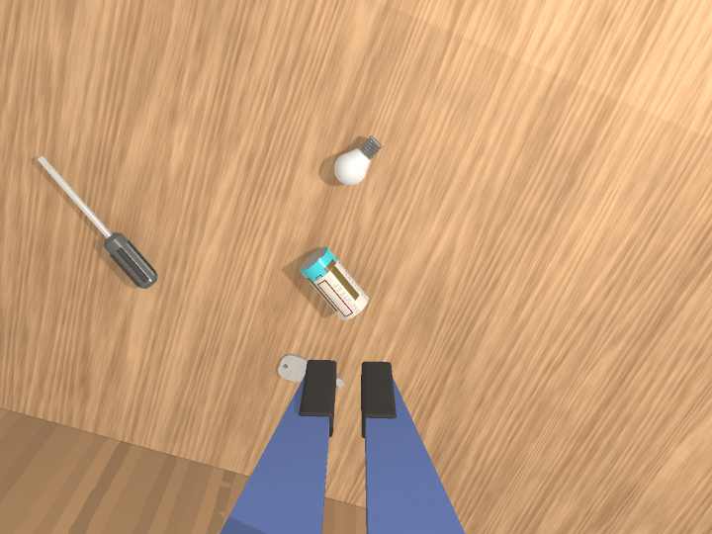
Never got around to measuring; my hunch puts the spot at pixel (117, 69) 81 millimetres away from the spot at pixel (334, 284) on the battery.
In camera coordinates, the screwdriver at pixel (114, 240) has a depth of 400 millimetres.
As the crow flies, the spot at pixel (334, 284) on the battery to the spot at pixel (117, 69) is 202 millimetres.
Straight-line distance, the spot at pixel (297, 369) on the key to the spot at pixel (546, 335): 199 millimetres.
